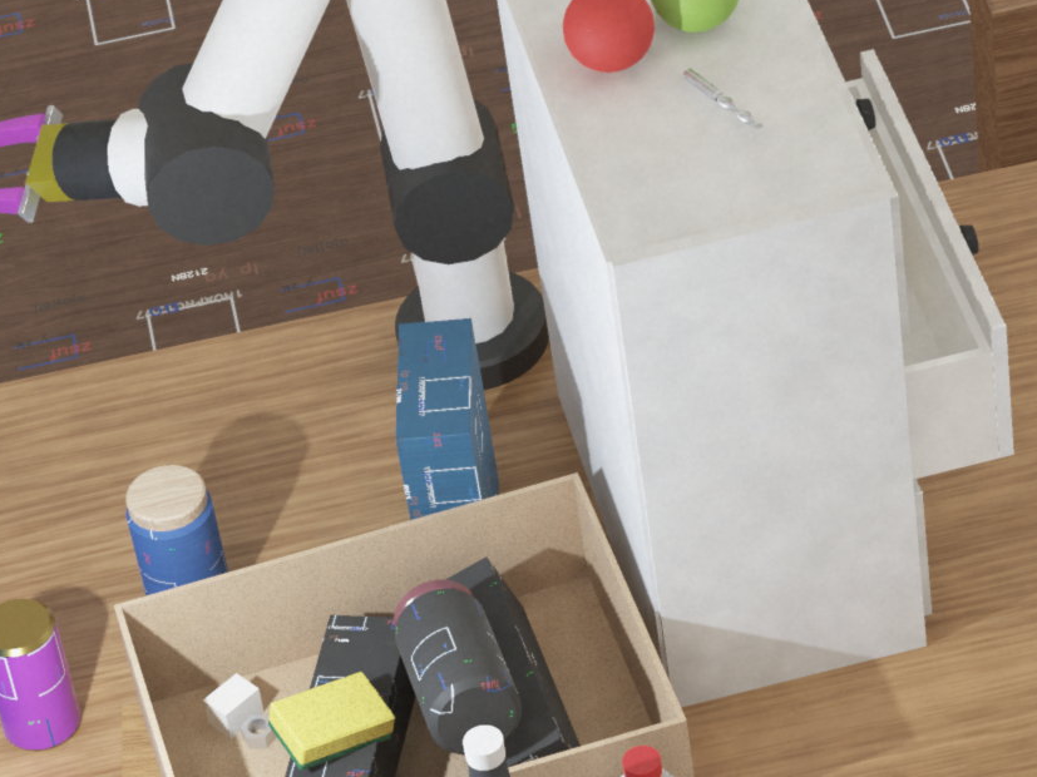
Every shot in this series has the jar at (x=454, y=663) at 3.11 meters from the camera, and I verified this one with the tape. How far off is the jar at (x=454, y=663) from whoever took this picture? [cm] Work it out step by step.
Depth = 311.0 cm (from the question)
There's nothing to calculate: the depth is 311.0 cm.
